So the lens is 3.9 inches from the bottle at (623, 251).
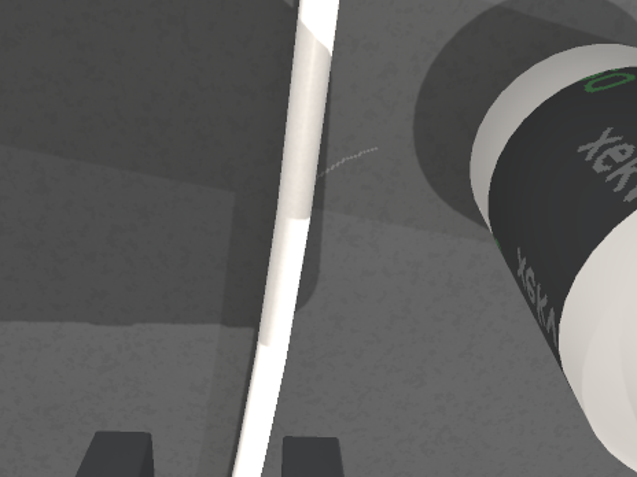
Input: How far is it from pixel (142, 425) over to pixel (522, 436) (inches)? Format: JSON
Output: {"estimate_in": 4}
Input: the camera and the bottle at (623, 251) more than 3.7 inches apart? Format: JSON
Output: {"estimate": true}
